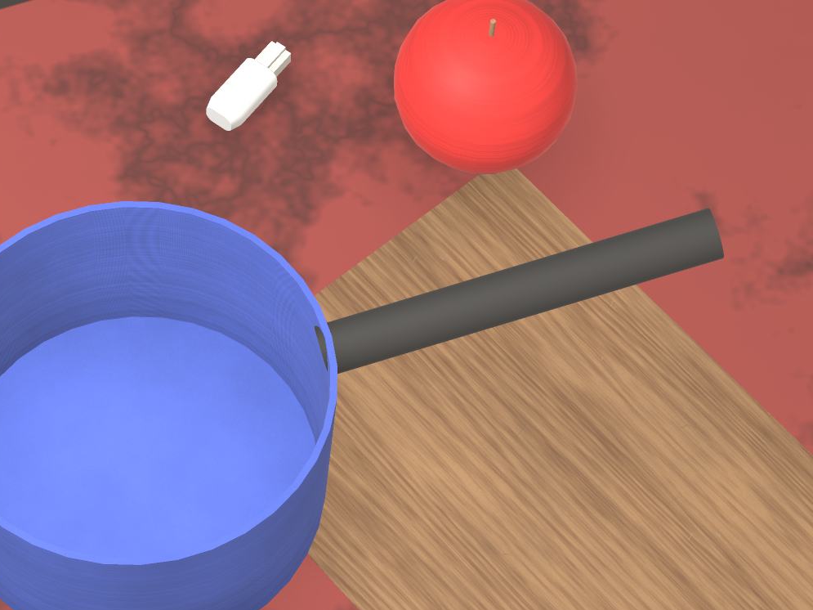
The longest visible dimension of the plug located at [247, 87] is 5 centimetres.
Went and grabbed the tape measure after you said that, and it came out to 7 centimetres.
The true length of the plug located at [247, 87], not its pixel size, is 7 centimetres.
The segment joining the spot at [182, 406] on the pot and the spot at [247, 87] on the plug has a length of 23 centimetres.
